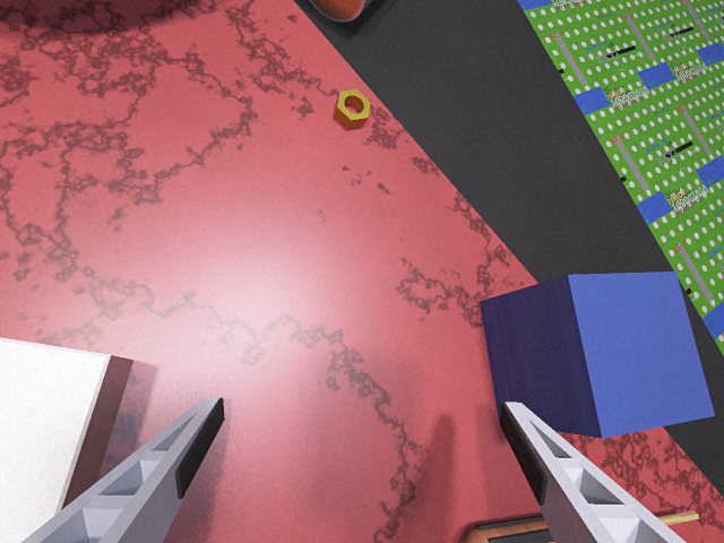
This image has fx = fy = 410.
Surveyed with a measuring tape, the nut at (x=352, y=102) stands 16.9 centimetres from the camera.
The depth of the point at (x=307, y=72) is 16.9 centimetres.
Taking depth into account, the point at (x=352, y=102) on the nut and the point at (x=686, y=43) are 206.2 centimetres apart.
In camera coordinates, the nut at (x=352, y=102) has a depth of 16.9 centimetres.
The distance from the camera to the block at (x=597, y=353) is 12.2 centimetres.
